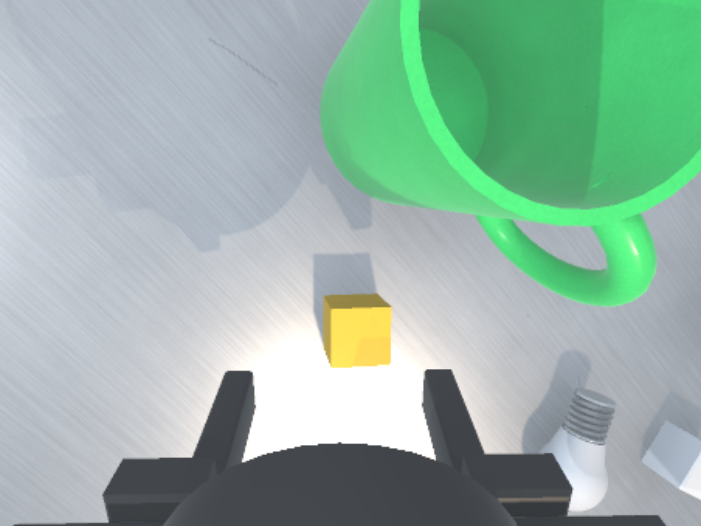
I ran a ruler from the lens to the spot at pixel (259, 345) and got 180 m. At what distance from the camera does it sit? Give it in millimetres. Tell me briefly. Roughly 184 mm. The 180 m figure must have the wrong number or unit.
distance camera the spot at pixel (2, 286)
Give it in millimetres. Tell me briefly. About 164 mm from the camera.
